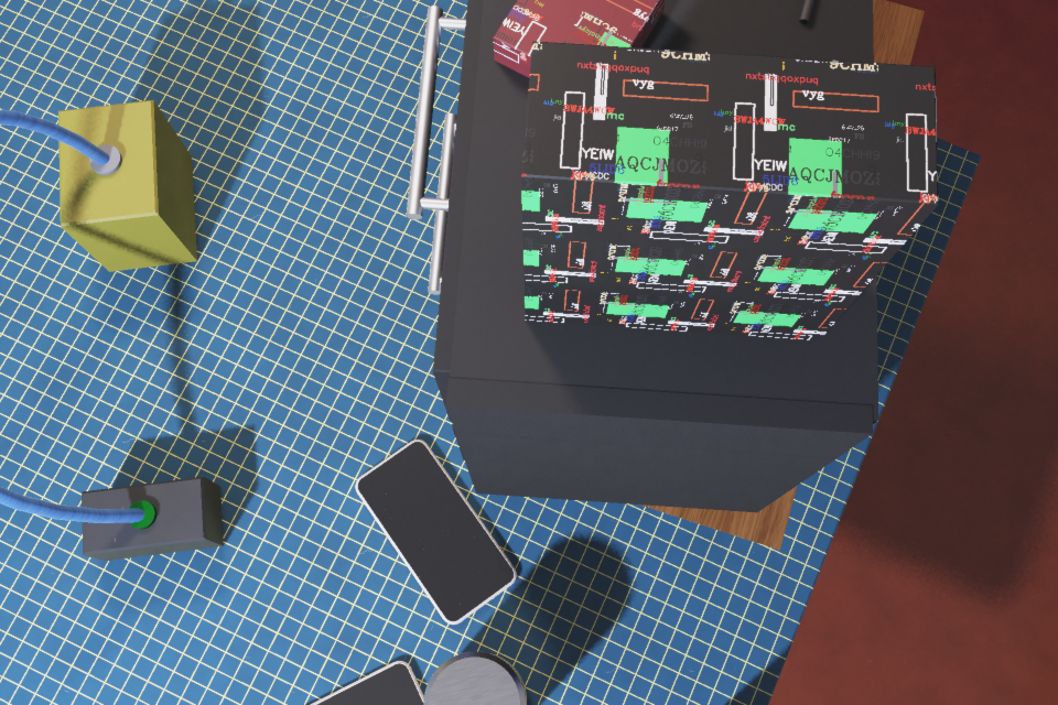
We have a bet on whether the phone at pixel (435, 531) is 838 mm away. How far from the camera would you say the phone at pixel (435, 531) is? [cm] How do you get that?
Real size ≈ 7.0 cm
Edge pixels: (401, 555), (471, 507)
Size in pixels = √((471 - 401)² + (555 - 507)²) = 85 px
Focal length ≈ 1130 px
Depth = focal length × real size / size in pixels = 1130 × 7.0 / 85 = 93.1 cm
